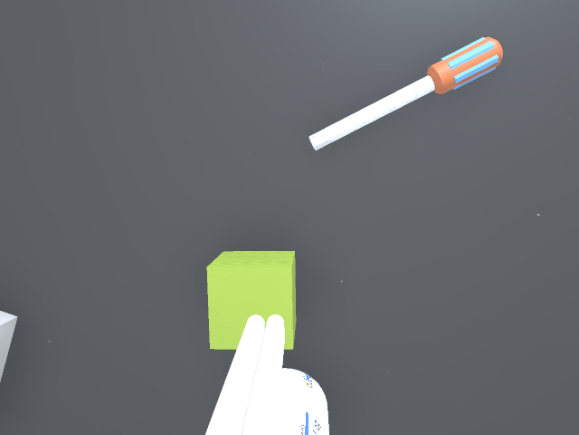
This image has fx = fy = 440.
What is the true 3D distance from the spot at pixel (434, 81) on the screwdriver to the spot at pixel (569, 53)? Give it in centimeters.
The vector from the spot at pixel (434, 81) on the screwdriver to the spot at pixel (569, 53) has a length of 8.3 cm.

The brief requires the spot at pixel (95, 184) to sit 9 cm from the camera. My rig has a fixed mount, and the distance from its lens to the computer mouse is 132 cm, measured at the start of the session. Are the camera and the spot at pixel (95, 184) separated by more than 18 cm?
yep

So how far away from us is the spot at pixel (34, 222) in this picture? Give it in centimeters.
Relative to the camera, the spot at pixel (34, 222) sits at a depth of 27.9 cm.

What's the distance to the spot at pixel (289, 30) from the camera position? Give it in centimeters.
The spot at pixel (289, 30) is at a depth of 25.9 cm.

